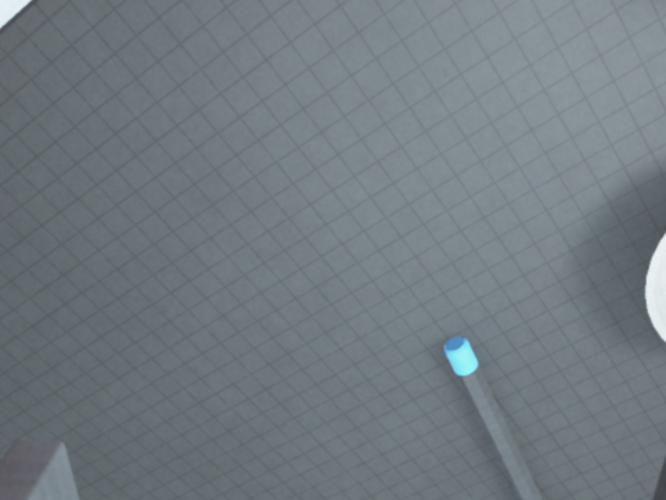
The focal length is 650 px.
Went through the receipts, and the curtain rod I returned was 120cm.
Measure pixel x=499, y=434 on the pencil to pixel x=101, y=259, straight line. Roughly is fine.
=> roughly 19cm
